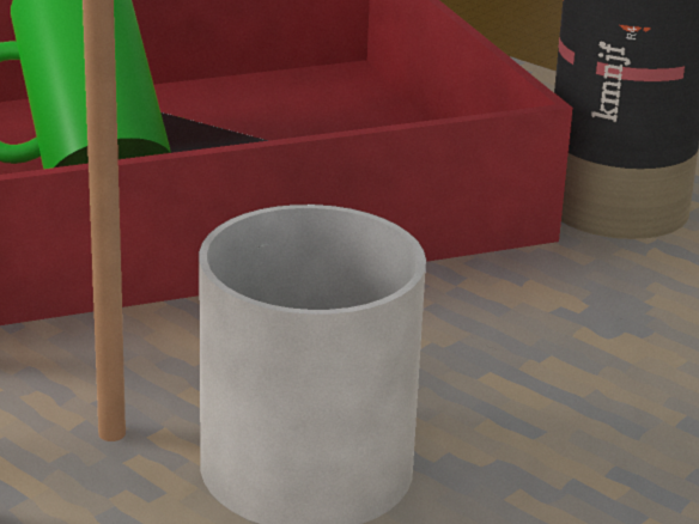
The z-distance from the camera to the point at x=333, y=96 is 100.2 centimeters.
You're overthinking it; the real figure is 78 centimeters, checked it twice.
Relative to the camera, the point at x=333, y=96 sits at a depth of 78 centimeters.
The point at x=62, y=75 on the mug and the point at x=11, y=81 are 12.5 centimeters apart.
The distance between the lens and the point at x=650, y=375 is 58 centimeters.
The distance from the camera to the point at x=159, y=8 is 76.8 centimeters.
